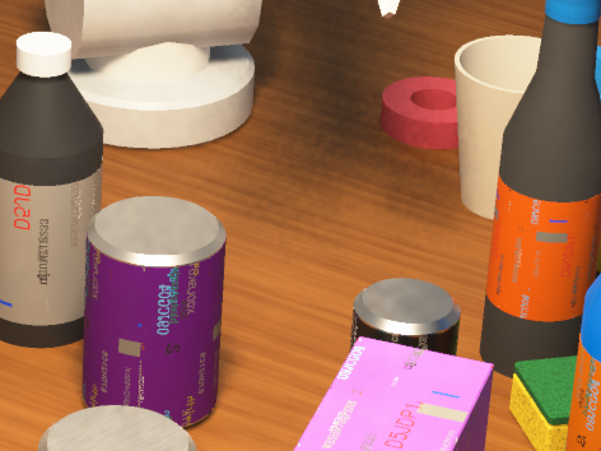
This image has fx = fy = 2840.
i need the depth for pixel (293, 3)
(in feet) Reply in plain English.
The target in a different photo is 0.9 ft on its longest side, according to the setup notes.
6.7 ft, roughly.
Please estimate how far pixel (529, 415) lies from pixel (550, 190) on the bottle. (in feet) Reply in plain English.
Around 0.4 ft.
